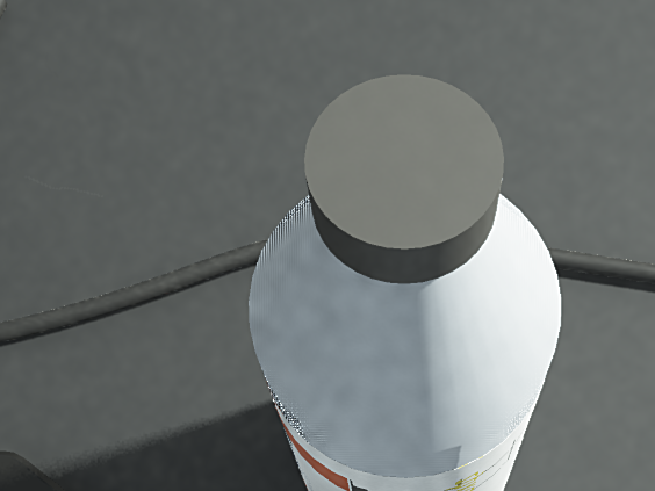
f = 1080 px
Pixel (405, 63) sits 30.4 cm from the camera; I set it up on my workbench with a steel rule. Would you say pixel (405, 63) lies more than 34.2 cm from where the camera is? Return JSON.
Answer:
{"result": false}
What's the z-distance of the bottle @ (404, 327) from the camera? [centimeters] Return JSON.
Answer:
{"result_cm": 13.9}
